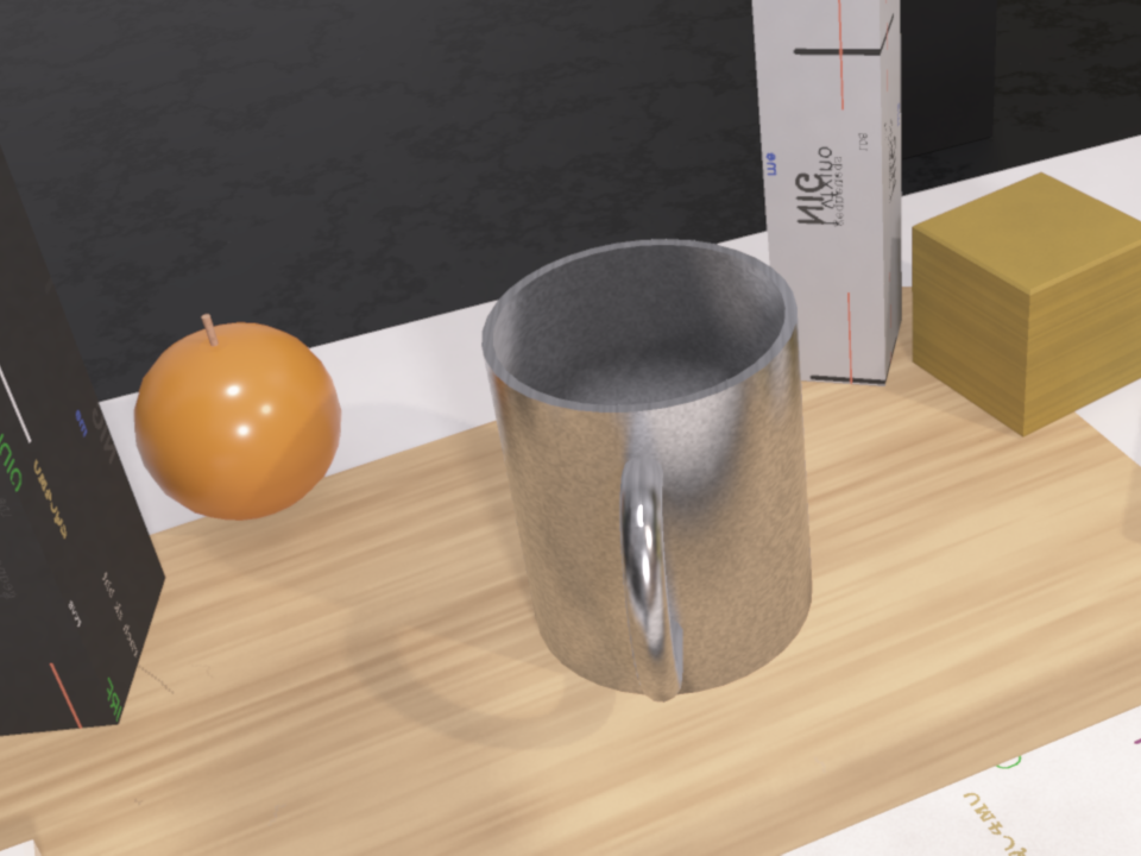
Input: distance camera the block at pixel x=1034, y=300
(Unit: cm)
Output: around 46.8 centimetres
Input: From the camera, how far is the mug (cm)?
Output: around 37.6 centimetres
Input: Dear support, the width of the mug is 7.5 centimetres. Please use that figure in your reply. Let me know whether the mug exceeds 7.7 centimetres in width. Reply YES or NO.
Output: NO
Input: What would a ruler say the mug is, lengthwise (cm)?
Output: around 12 centimetres
